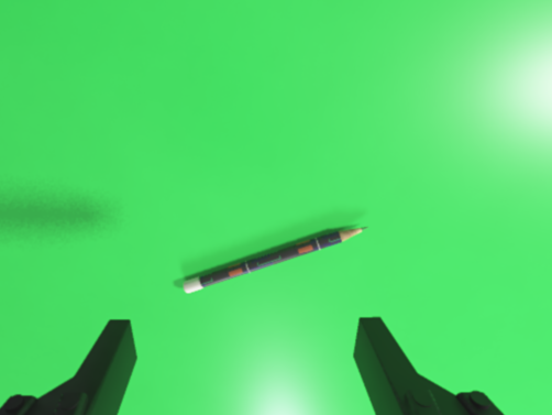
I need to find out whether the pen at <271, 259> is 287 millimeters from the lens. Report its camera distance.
233 millimeters.

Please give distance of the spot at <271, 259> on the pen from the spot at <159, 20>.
158 millimeters.

